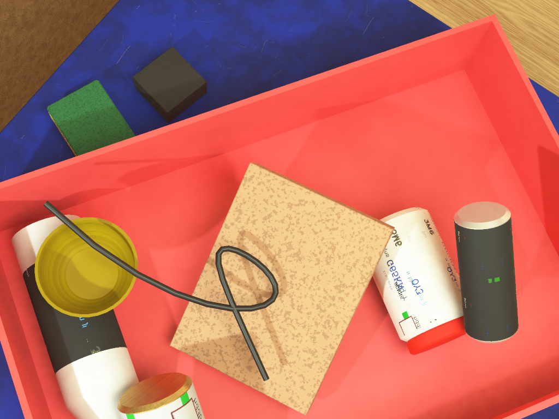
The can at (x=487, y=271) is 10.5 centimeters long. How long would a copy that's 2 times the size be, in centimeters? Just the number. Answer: 21
